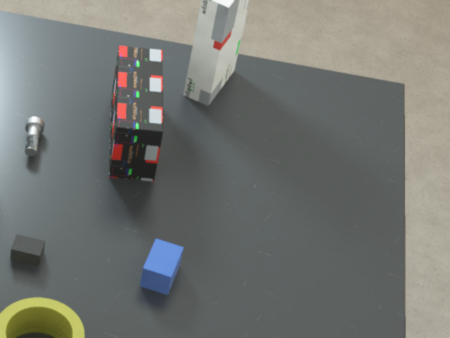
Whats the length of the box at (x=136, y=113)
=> 0.18 m
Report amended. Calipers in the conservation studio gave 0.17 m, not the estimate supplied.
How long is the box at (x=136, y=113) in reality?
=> 0.17 m
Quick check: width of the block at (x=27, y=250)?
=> 0.04 m
